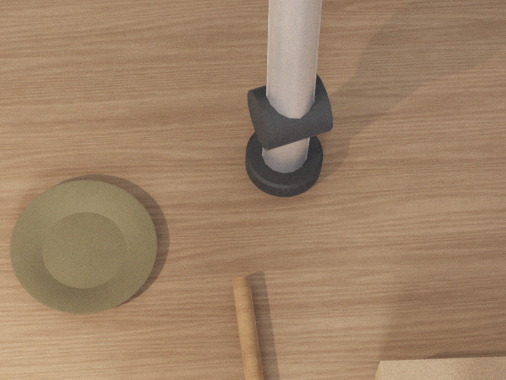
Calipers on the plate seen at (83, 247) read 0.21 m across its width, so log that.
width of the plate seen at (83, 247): 0.21 m
